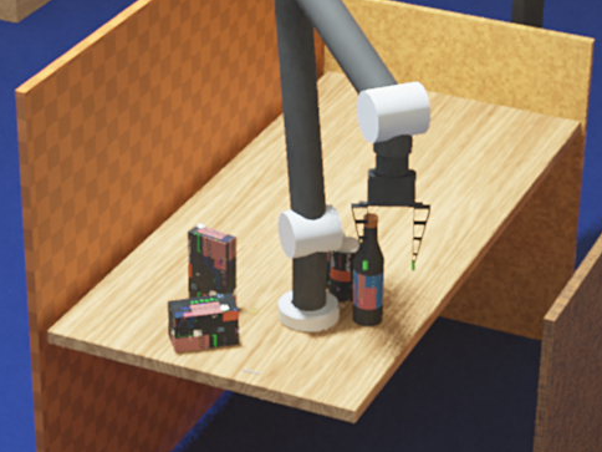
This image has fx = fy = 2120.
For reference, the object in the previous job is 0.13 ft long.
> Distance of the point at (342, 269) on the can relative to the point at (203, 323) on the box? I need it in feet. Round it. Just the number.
1
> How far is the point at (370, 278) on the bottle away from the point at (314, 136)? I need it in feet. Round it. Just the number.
1
